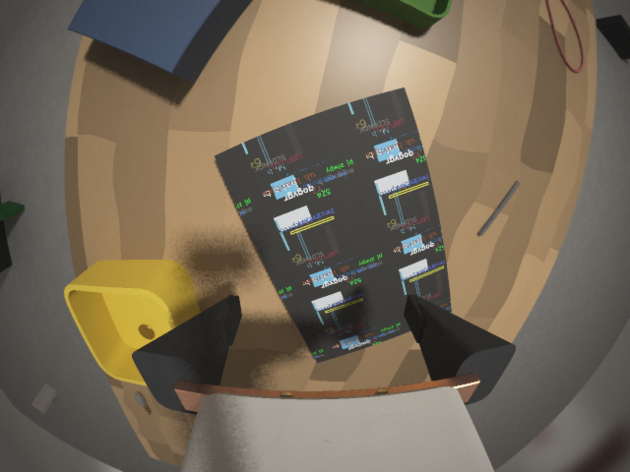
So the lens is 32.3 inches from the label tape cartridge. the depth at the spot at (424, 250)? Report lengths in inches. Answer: 8.4 inches.
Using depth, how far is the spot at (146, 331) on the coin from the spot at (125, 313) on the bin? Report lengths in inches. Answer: 1.2 inches.
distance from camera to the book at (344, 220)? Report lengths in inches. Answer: 7.9 inches.
